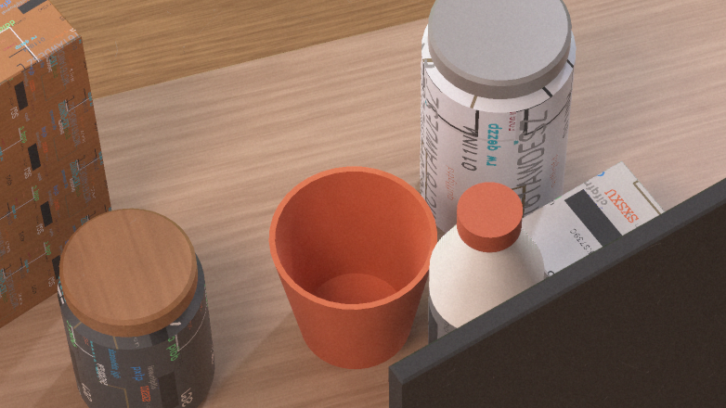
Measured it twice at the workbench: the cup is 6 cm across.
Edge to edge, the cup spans 6 cm.
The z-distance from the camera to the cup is 105 cm.
